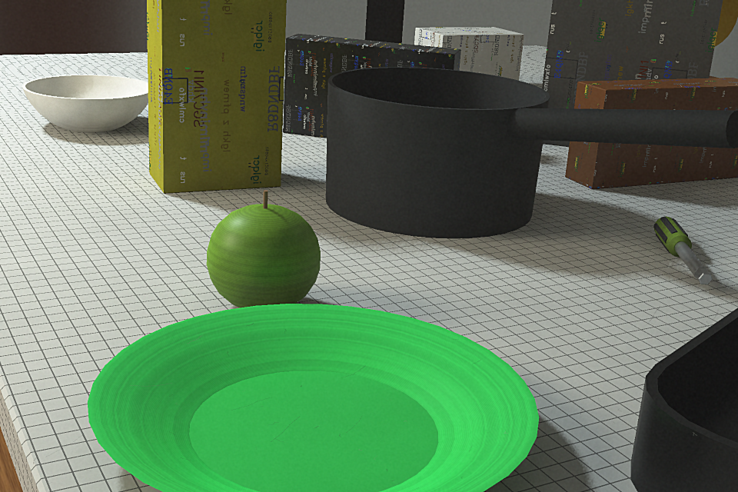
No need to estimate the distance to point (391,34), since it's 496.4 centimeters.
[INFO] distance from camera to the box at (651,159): 104.9 centimeters.
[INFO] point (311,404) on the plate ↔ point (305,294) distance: 13.3 centimeters.
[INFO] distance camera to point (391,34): 496.4 centimeters.
